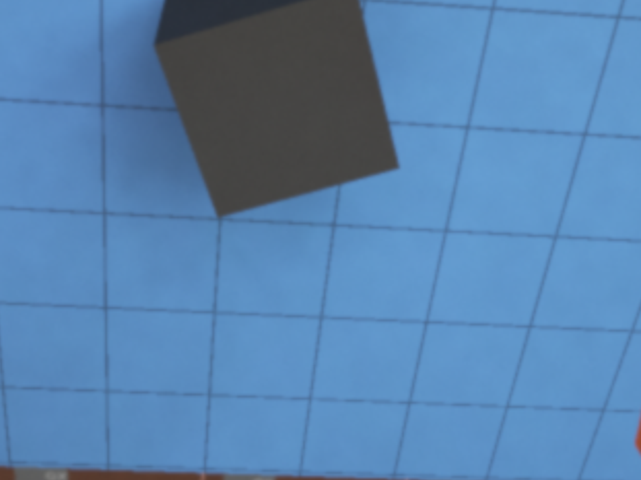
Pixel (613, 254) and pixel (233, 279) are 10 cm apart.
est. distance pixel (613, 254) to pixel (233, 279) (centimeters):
10
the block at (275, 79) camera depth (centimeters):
16
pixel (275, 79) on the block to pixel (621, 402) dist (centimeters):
16
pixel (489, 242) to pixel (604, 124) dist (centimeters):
4
